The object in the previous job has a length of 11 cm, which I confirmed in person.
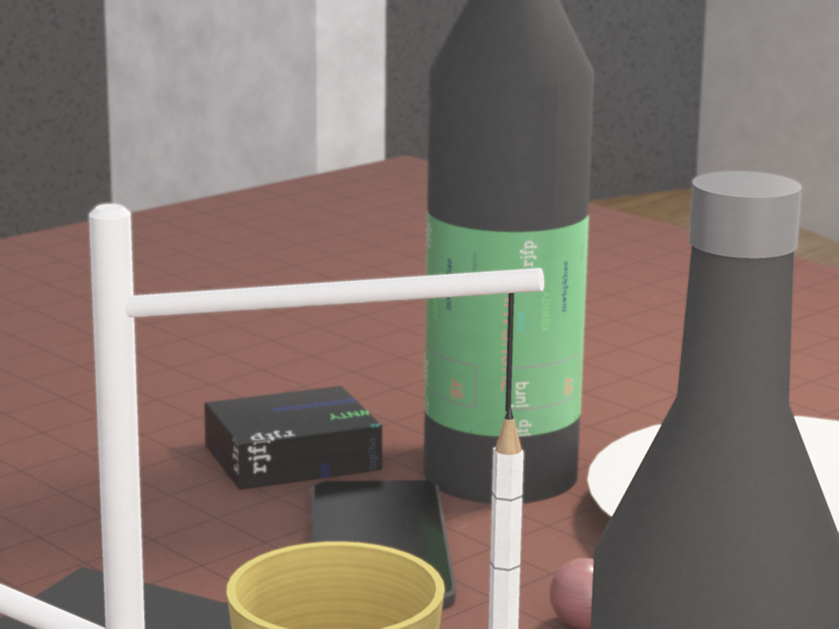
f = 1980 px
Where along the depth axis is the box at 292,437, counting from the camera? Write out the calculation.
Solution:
Actual span ~ 10.5 cm
Edges: (207, 447), (381, 426)
Span in pixels = sqrt((381 - 207)**2 + (447 - 426)**2) = 175 px
Distance = focal length * actual span / span in pixels = 1980 * 10.5 / 175 = 118.8 cm
